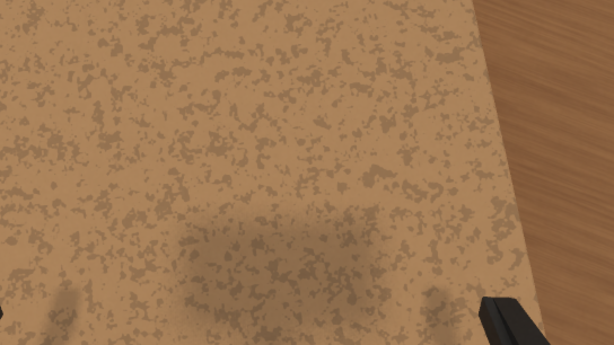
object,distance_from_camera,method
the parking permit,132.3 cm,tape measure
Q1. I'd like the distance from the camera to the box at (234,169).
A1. around 17.6 cm

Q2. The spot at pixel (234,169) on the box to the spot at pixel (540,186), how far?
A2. around 14.6 cm

